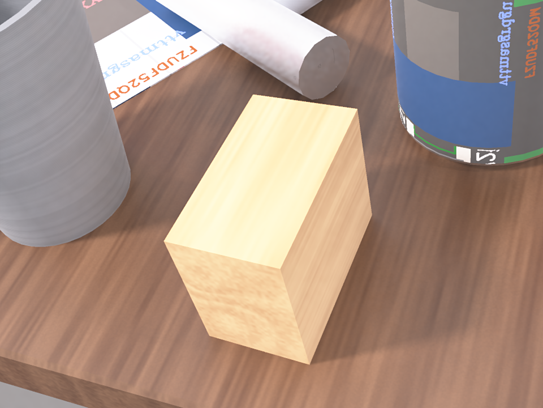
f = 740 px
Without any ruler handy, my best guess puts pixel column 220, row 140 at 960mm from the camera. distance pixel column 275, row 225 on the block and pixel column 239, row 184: 20mm
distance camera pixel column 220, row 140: 295mm
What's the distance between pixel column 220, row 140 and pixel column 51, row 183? 73mm
